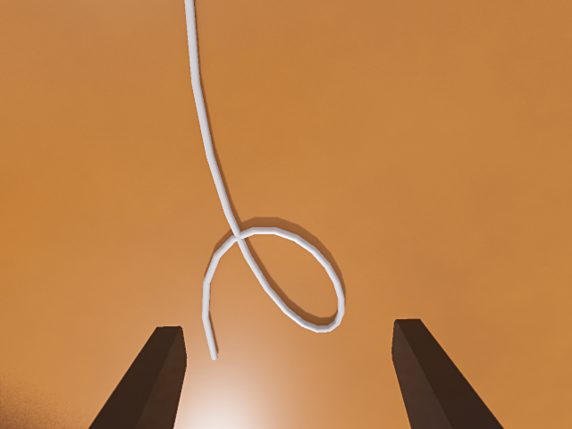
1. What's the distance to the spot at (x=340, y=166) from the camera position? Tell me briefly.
About 20.4 centimeters from the camera.
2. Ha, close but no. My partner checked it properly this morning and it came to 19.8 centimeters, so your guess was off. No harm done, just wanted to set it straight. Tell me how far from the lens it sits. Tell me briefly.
According to the information above, 19.8 centimeters.
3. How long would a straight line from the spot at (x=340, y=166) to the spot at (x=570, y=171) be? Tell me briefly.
Straight line: 10.9 centimeters.
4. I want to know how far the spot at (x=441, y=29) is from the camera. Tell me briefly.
17.7 centimeters from the camera.
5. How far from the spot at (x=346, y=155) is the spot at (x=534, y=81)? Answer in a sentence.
I get 8.6 centimeters.
